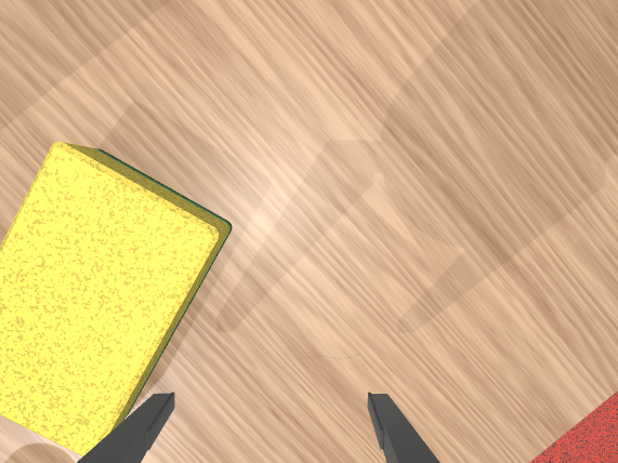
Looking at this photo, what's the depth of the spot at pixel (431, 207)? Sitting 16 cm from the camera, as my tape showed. 16 cm.
